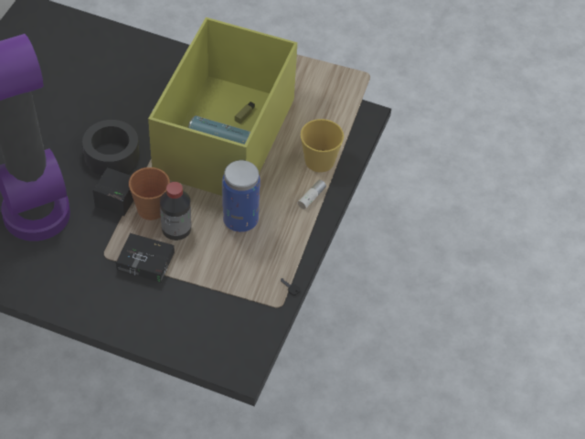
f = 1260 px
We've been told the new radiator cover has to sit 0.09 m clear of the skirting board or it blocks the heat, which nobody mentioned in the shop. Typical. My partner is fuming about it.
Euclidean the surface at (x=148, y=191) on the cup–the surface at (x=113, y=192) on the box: 0.08 m
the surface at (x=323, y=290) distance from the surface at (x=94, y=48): 0.88 m
